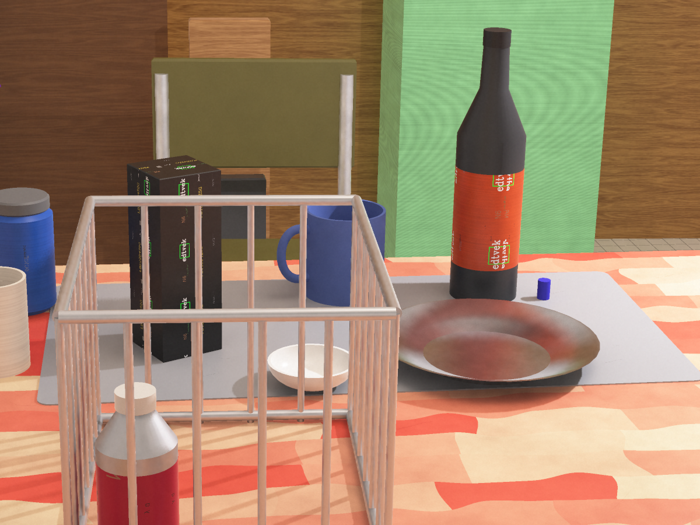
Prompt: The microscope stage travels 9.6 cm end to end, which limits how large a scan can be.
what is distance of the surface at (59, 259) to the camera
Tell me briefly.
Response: The z-distance from the camera to the surface at (59, 259) is 371 cm.

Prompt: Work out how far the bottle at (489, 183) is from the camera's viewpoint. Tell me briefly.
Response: Seen from the camera, the bottle at (489, 183) lies at a depth of 155.9 cm.

